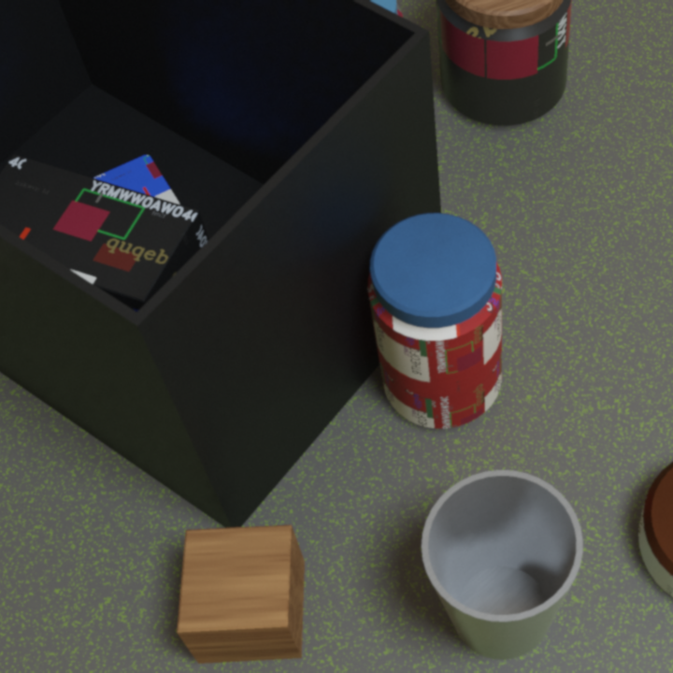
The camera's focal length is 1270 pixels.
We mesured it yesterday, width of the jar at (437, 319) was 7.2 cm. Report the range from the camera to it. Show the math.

Physical size ≈ 7.2 cm (from the question)
Opposite edges: (373, 321), (501, 321)
Size in the image = 501 - 373 = 128 px
Distance = focal length × physical size / size in the image = 1270 × 7.2 / 128 = 71.4 cm
